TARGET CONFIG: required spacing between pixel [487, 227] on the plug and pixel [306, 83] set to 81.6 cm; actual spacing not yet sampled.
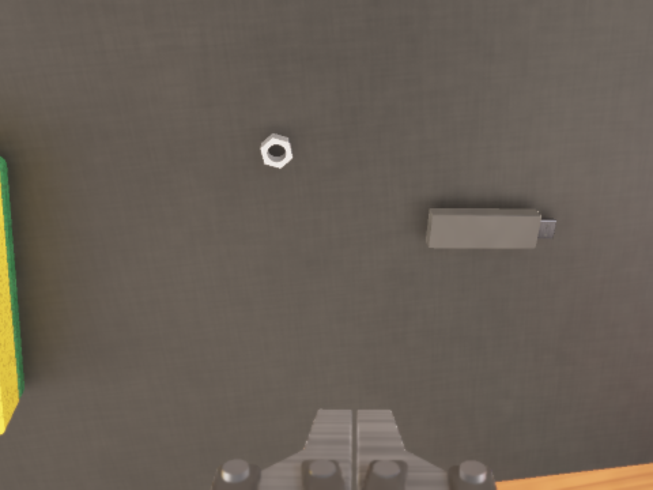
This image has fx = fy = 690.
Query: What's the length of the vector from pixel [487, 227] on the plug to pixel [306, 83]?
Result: ~8.4 cm
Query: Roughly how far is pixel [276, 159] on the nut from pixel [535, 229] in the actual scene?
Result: ~9.8 cm
